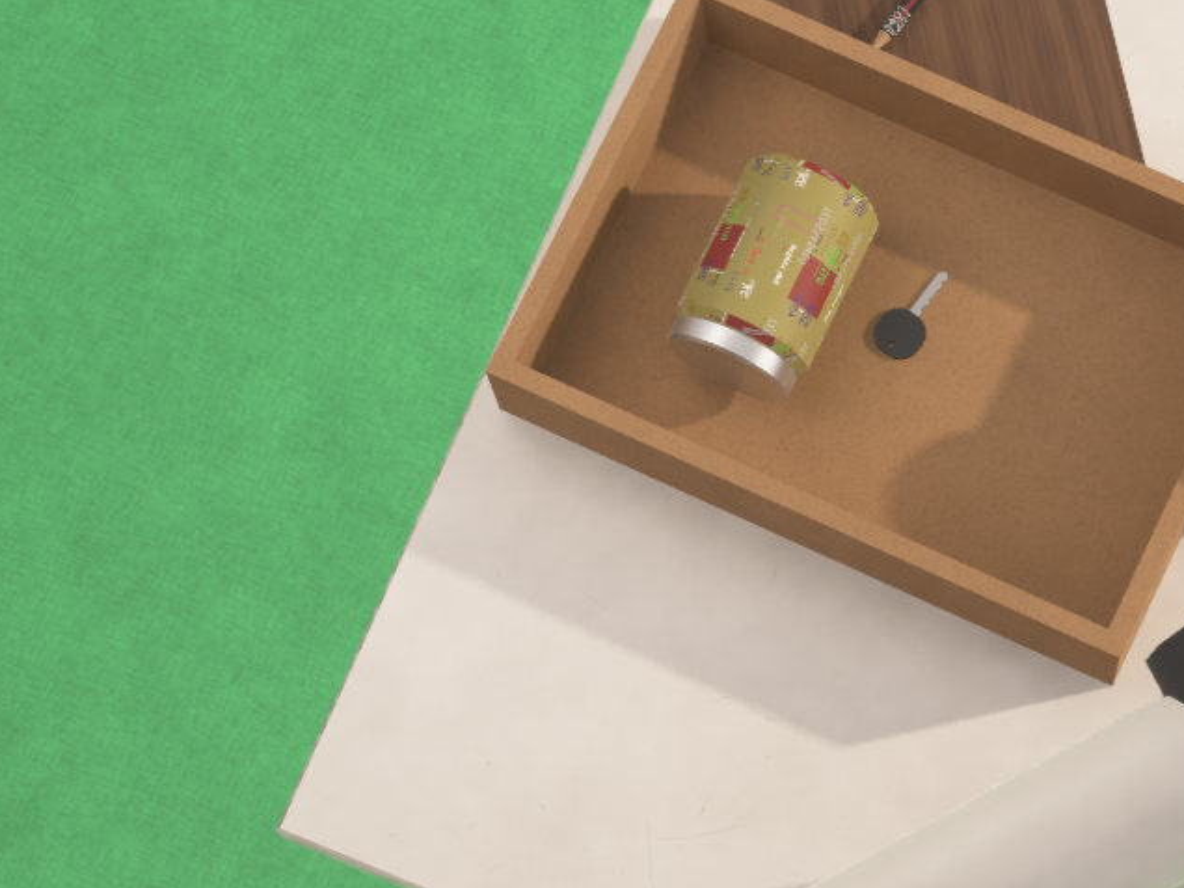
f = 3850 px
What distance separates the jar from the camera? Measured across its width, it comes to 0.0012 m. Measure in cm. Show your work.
0.0012 m can't be right, so I'll go by the picture.
Real size ≈ 8.0 cm
Edges: (707, 244), (837, 308)
Size in pixels = √((837 - 707)² + (308 - 244)²) = 145 px
Distance = focal length · real size / size in pixels = 3850 · 8.0 / 145 = 212.4 cm
